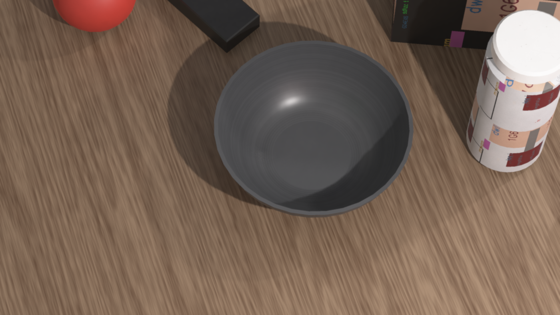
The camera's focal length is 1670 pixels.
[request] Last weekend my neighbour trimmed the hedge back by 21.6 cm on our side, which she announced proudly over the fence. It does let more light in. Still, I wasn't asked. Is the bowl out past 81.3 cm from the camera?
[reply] Yes
